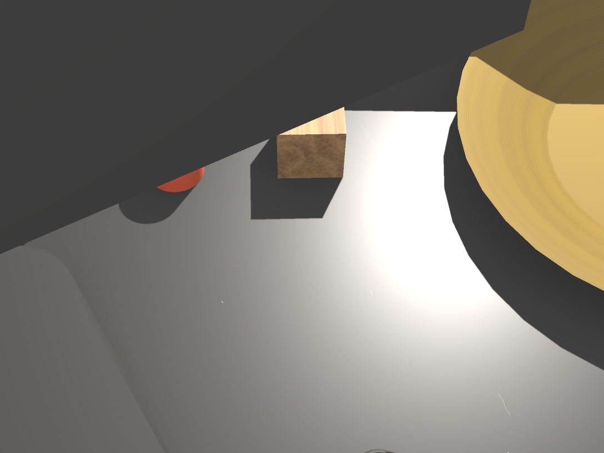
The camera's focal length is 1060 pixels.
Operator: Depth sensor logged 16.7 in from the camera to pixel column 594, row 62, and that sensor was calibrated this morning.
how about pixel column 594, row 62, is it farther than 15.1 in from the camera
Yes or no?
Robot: yes
